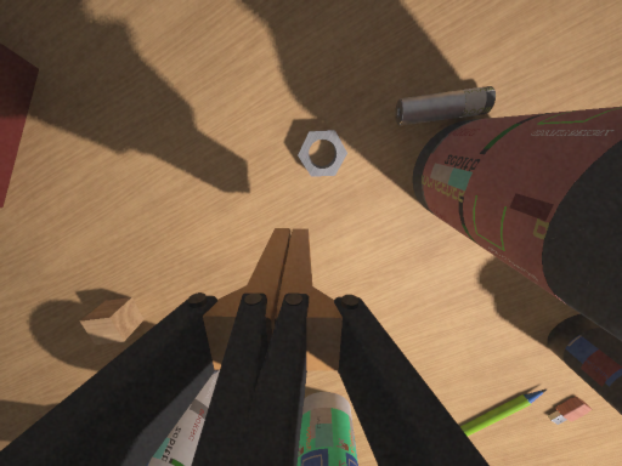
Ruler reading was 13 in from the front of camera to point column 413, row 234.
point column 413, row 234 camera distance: 13 in
